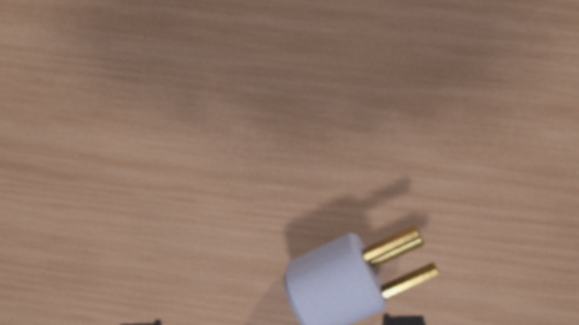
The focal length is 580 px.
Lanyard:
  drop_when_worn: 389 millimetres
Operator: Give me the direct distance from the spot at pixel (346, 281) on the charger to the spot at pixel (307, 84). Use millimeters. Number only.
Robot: 62
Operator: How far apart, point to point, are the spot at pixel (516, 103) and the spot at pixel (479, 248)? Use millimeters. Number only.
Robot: 47
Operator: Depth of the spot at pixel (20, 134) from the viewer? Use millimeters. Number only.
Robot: 191
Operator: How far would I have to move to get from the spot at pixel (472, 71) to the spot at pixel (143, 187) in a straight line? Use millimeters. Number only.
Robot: 111
